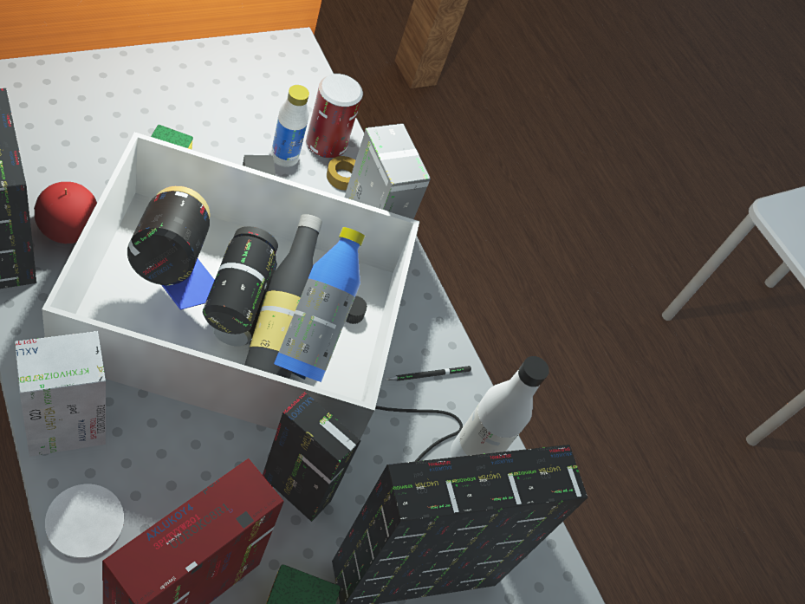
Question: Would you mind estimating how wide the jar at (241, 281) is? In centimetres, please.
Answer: 6.2 centimetres

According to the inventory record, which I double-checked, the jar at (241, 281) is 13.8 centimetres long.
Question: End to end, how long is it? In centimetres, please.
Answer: 13.8 centimetres

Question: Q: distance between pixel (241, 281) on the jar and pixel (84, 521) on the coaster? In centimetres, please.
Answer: 33.2 centimetres

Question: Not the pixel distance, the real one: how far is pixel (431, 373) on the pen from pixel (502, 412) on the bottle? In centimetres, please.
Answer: 19.9 centimetres

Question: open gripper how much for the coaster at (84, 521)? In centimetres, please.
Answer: 8.5 centimetres

